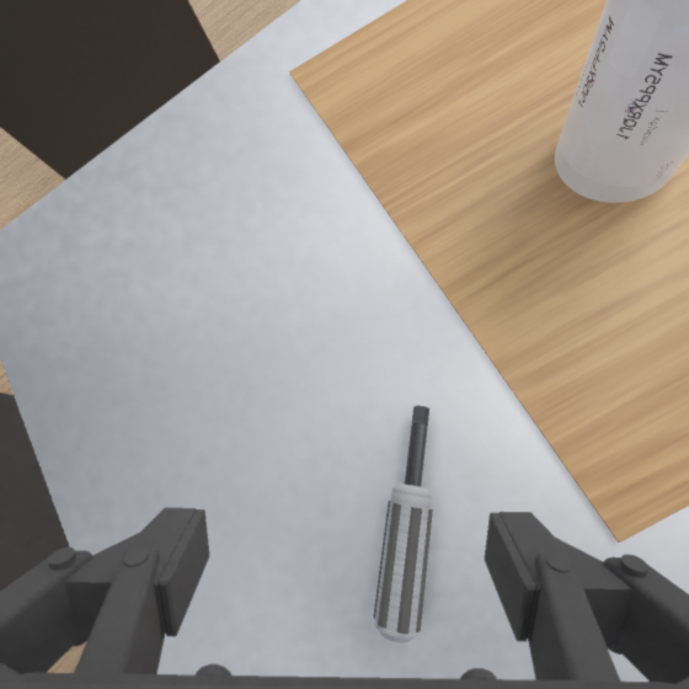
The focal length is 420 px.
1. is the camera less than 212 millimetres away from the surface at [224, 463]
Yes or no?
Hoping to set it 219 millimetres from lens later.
No.
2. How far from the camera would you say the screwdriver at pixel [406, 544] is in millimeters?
205
